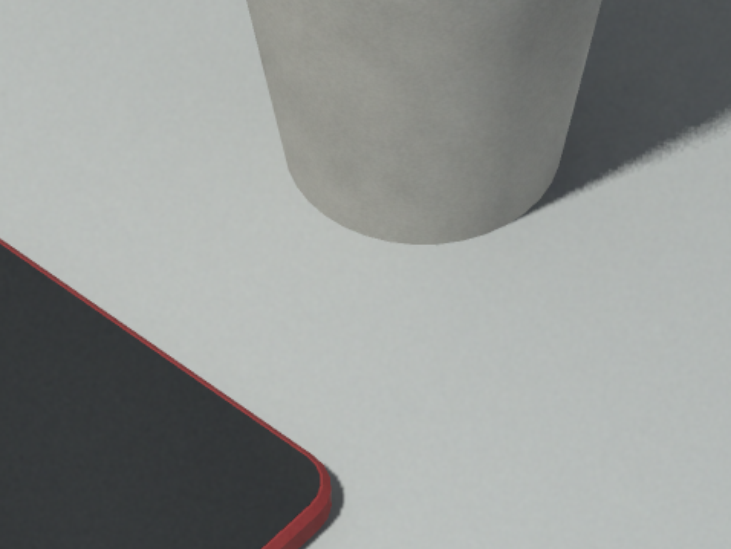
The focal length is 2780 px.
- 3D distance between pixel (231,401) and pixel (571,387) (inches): 3
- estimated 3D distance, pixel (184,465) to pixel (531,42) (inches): 4
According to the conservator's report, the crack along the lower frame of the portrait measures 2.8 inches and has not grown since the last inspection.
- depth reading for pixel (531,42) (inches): 21
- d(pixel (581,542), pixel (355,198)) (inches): 4
